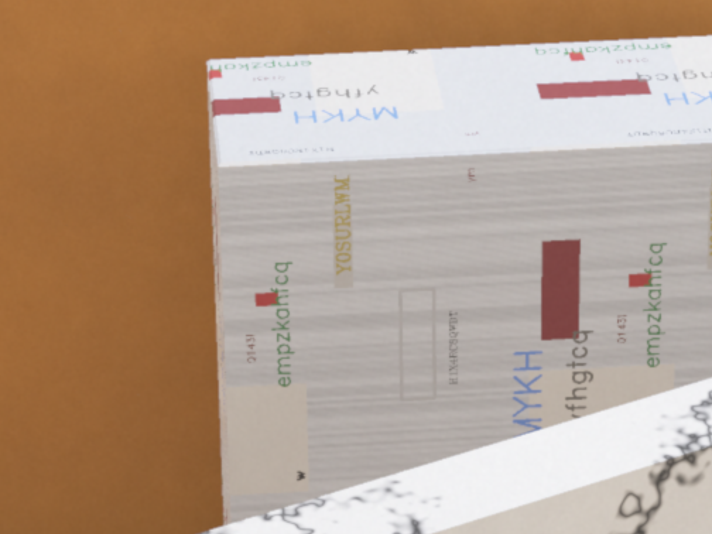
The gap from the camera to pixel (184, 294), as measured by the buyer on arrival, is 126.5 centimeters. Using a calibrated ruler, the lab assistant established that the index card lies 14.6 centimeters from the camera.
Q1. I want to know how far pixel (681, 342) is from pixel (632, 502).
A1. 35.2 centimeters

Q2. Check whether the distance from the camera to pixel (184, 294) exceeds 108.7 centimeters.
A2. yep

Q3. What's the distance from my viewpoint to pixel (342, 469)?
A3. 116.1 centimeters

